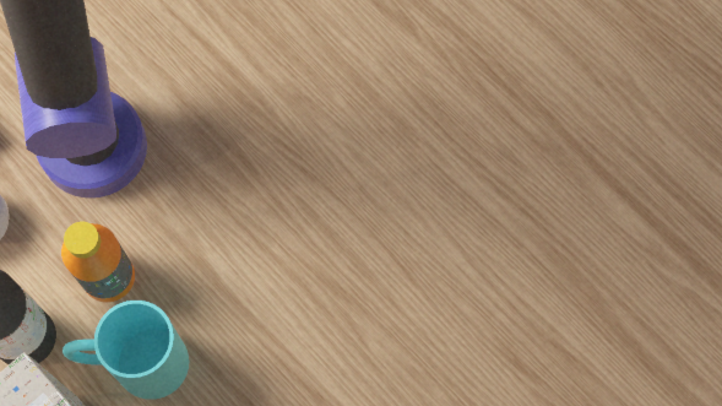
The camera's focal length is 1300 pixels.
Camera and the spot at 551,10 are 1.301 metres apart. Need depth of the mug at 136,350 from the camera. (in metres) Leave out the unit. 1.189
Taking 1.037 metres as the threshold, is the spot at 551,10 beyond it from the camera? Yes
